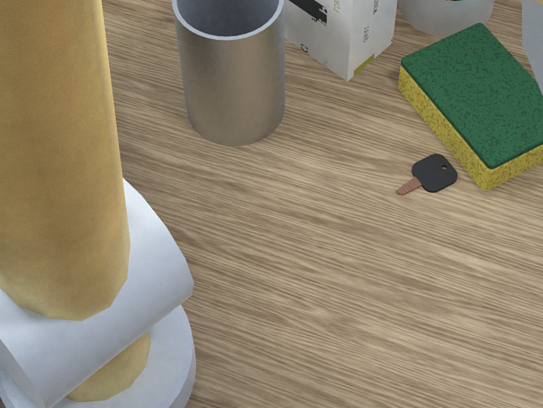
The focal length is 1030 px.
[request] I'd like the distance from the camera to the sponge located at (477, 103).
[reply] approx. 726 mm
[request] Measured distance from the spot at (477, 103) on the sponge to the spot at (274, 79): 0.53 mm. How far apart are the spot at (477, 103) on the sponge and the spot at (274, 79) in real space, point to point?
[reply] 0.53 mm can't be right. It looks like about 145 mm.
